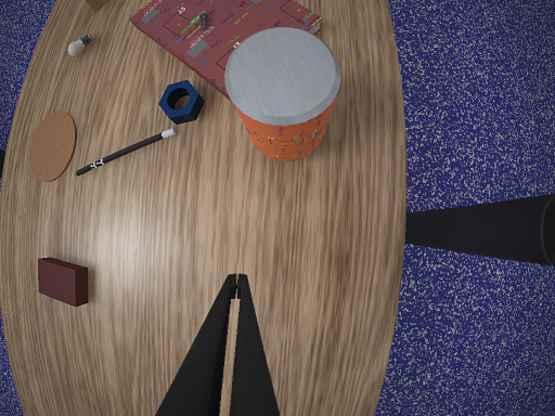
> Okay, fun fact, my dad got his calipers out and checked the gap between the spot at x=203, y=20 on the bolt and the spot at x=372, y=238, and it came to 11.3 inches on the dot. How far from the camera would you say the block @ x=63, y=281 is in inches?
Roughly 9.9 inches
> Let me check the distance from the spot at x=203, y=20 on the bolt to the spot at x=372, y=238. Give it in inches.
11.3 inches
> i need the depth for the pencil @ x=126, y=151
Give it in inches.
Roughly 10.6 inches
